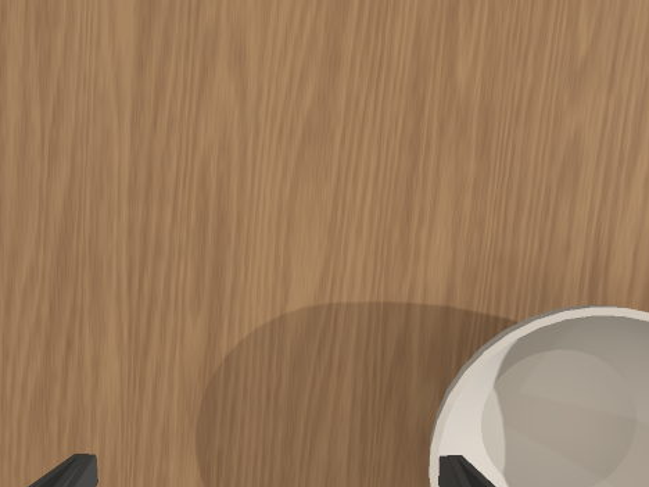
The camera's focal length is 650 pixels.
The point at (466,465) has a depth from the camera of 135 millimetres.
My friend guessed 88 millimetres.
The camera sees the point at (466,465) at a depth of 135 millimetres.
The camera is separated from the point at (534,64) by 255 millimetres.
